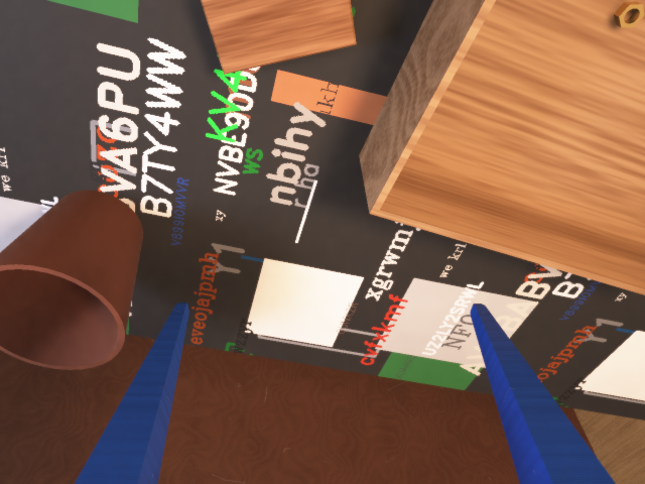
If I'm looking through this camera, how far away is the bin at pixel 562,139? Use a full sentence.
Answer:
The bin at pixel 562,139 is at a depth of 10.4 in.
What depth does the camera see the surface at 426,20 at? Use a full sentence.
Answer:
The surface at 426,20 sits 8.7 in from the camera.
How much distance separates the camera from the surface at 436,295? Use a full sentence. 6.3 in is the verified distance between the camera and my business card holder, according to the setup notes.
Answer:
The depth of the surface at 436,295 is 13.5 in.
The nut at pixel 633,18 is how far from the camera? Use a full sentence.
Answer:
The range from the camera to the nut at pixel 633,18 is 8.8 in.
